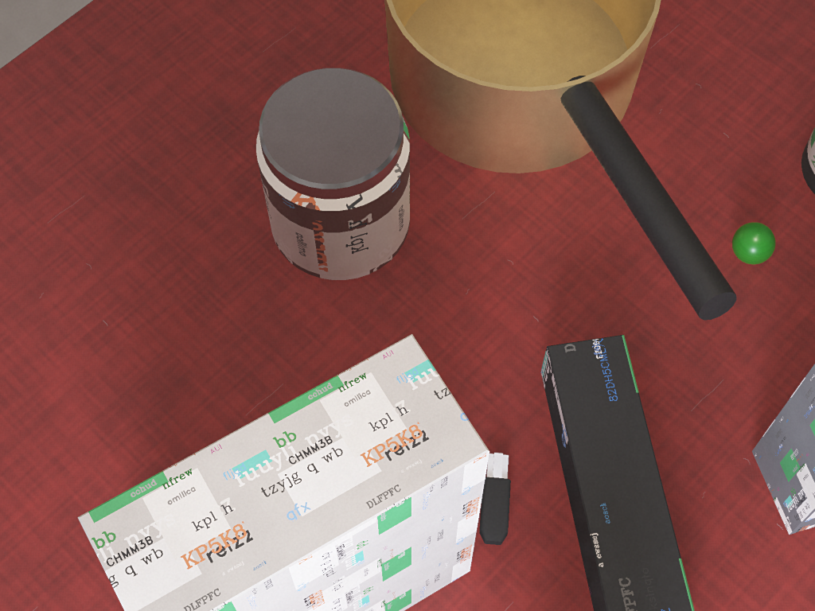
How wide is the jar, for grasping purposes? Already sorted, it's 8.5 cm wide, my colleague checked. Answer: 8.5 cm.
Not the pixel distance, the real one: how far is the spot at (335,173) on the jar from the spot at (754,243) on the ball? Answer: 26.6 cm.
